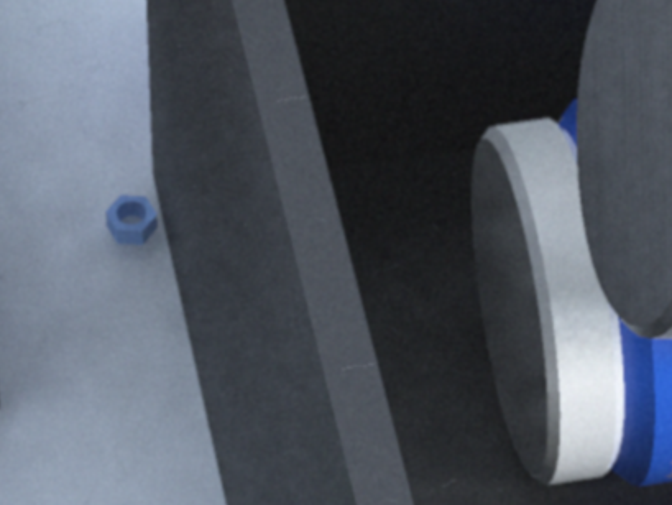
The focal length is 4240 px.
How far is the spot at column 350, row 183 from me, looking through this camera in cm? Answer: 91.7
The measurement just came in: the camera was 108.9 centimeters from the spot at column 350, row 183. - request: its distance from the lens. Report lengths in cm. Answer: 108.9
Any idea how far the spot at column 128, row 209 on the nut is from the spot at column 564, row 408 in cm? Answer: 16.1
